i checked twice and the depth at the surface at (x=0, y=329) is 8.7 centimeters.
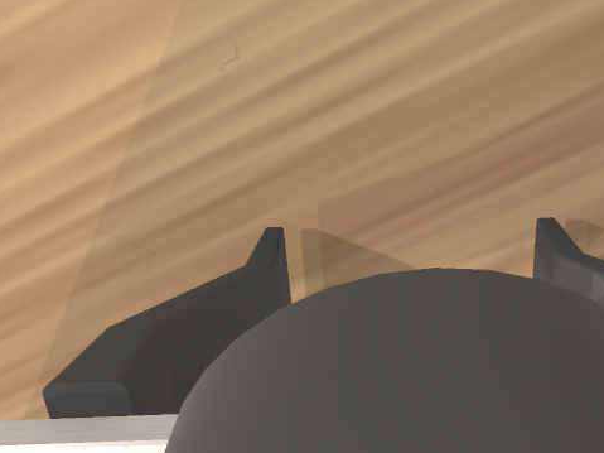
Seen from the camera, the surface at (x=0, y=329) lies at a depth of 8.7 centimeters.
